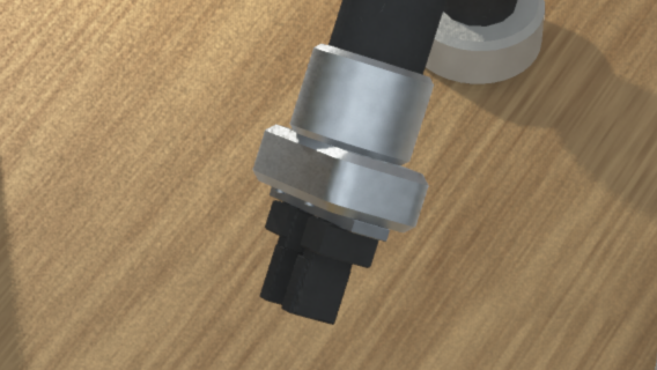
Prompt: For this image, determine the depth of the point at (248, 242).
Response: The depth is 5 ft.

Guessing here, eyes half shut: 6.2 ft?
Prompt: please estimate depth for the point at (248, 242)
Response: Around 5 ft.

